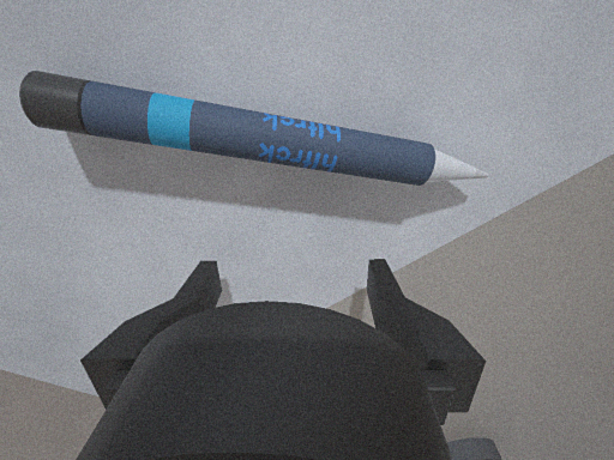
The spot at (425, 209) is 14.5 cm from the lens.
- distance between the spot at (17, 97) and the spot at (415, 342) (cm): 14.9
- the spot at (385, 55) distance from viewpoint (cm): 10.2
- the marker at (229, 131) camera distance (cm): 9.8
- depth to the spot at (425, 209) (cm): 14.5
